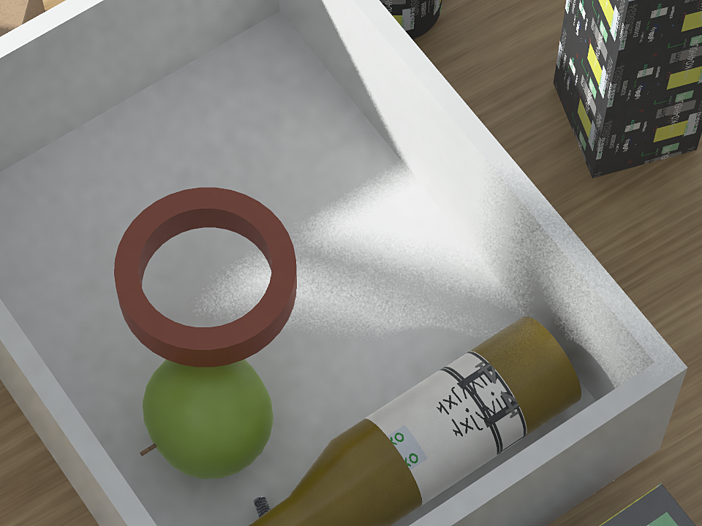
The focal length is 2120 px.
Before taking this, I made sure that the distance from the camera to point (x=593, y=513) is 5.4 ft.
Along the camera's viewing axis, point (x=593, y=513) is 5.4 ft out.
